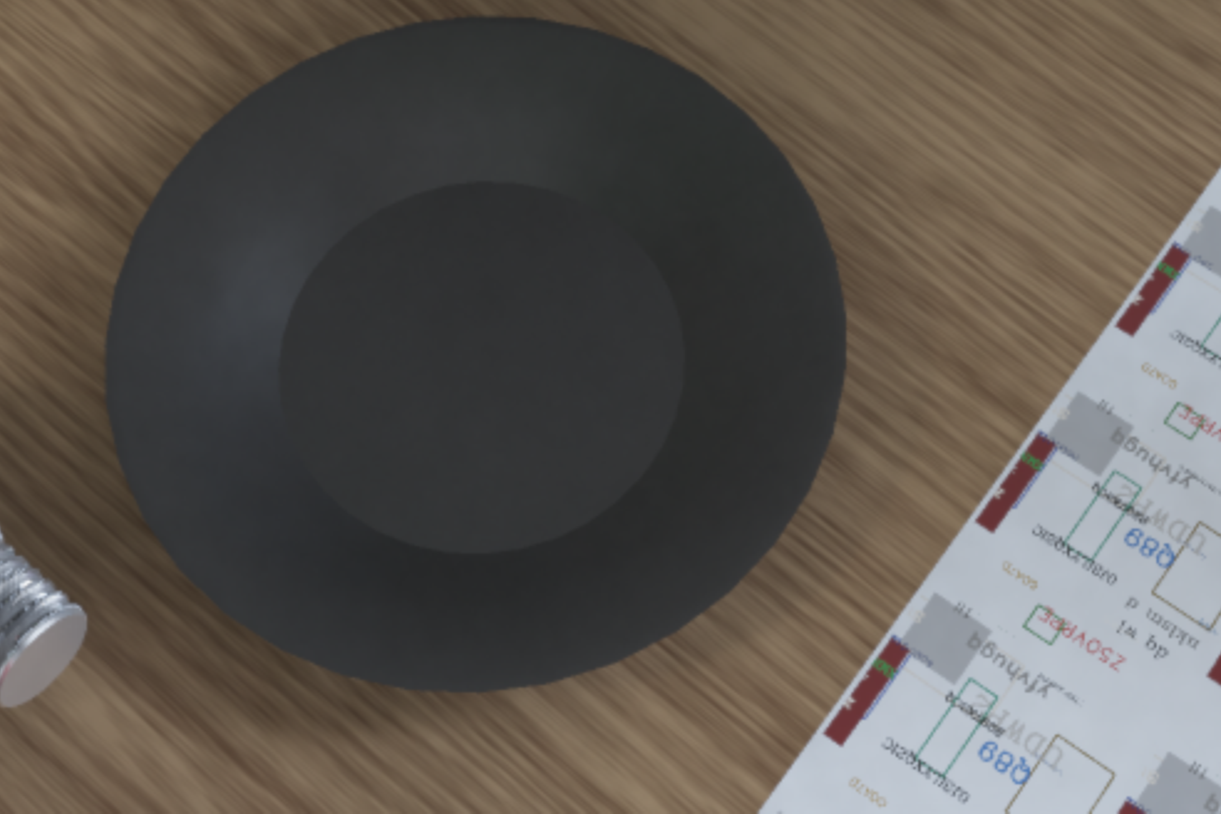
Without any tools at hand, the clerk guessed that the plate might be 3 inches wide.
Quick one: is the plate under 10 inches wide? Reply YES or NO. YES
